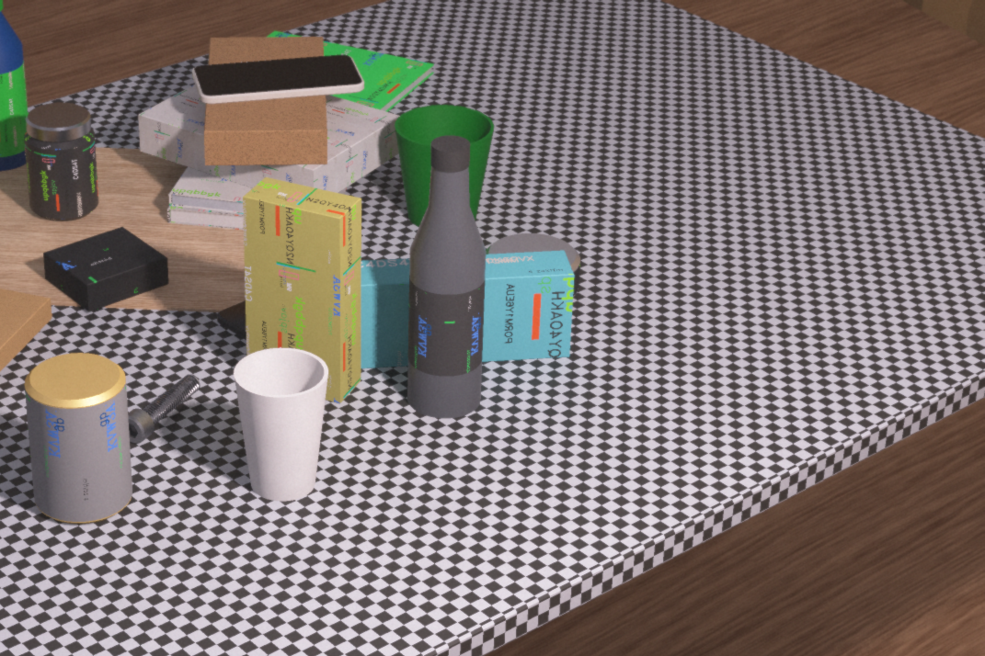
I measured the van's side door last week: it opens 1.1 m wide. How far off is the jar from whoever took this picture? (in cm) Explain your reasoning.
True span ≈ 10.9 cm
Opposite edges: (56, 103), (65, 221)
Span in pixels = √((65 - 56)² + (221 - 103)²) = 118 px
Focal length ≈ 2240 px
Depth = focal length × true span / span in pixels = 2240 × 10.9 / 118 = 206.9 cm
